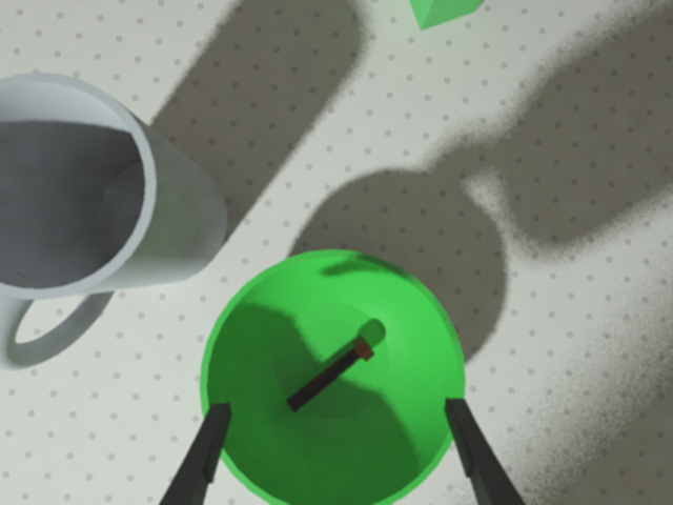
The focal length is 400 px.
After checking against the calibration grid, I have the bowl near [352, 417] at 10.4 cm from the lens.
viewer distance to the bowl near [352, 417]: 10.4 cm
